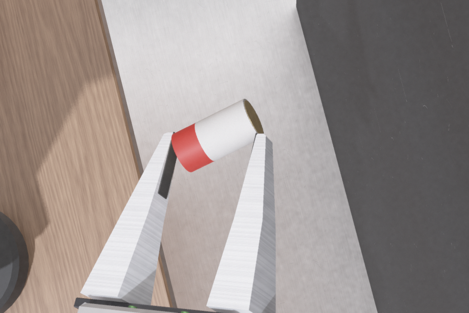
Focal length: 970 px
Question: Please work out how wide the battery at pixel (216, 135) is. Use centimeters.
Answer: 2.5

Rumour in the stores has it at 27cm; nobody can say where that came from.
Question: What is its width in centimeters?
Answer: 2.5

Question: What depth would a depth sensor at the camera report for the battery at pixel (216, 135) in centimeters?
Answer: 57.2

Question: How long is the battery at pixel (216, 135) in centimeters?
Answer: 5.4

